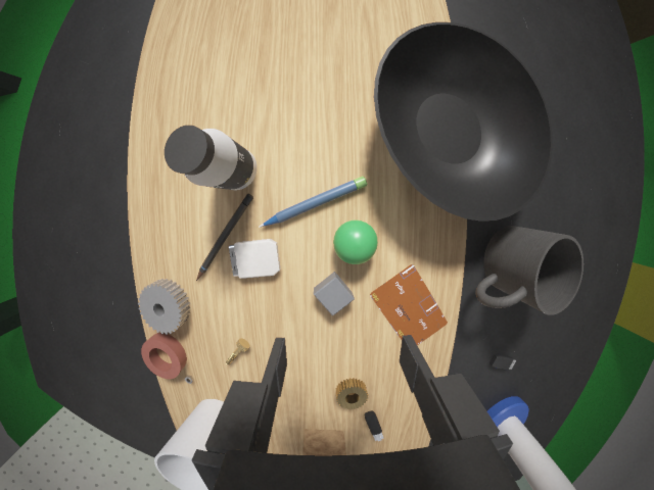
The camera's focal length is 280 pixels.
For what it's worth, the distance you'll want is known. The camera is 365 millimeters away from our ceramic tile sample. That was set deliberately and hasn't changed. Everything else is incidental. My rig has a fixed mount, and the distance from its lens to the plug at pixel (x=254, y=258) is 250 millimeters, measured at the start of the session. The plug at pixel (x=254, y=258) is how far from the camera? The depth is 250 millimeters.
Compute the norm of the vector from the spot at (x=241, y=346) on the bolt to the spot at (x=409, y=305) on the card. Straight line: 177 millimeters.
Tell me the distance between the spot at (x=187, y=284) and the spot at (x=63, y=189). It comes to 231 millimeters.
